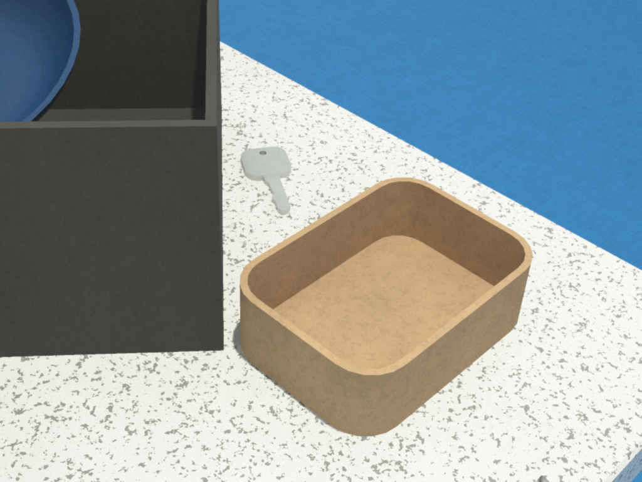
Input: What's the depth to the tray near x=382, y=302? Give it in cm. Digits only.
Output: 47.4
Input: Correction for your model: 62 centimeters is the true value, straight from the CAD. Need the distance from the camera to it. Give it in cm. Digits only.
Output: 62
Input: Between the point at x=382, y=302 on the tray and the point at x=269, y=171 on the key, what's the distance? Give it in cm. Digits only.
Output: 15.2
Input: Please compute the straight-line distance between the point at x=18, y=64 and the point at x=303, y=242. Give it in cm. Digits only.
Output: 21.2
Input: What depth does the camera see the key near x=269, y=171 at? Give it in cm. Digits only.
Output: 71.9
